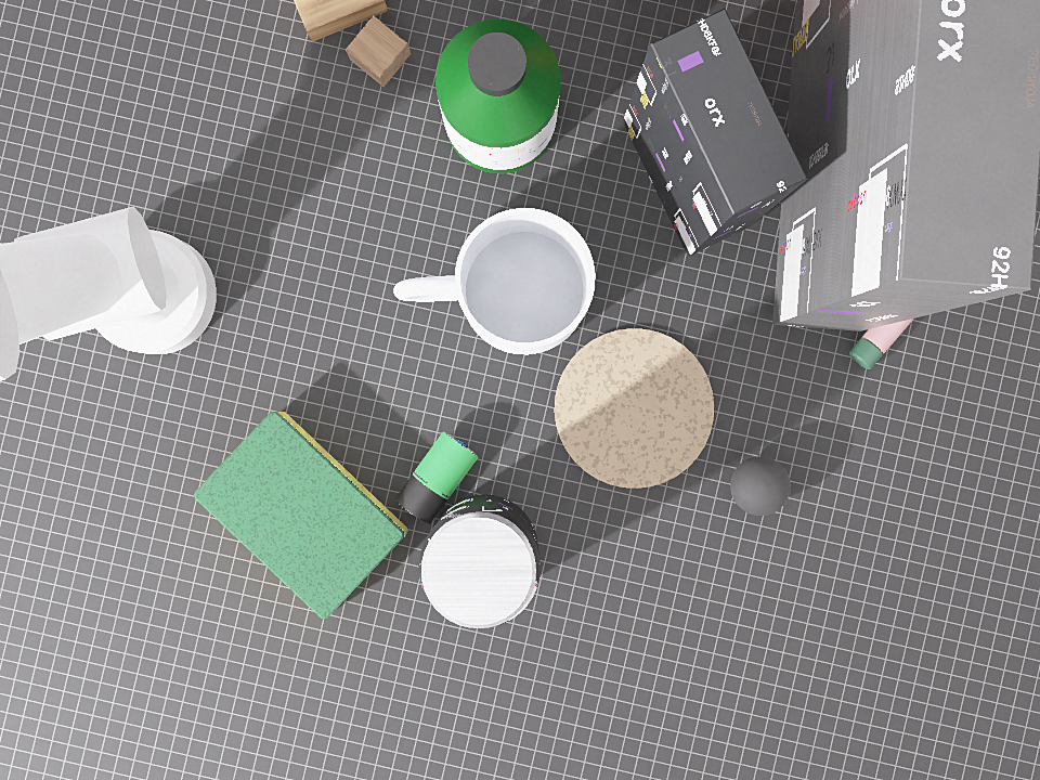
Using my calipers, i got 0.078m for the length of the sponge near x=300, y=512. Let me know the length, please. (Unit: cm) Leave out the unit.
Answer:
7.8
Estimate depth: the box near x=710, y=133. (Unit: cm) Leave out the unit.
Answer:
50.6
